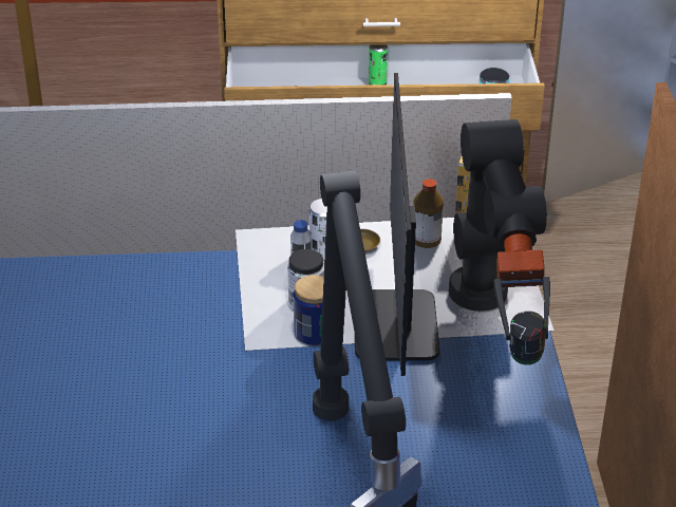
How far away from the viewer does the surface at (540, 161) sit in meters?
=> 4.75 m.
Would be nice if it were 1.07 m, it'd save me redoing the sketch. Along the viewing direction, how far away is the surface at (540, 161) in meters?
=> 4.75 m.
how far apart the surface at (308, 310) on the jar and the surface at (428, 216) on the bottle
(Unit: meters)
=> 0.42 m.
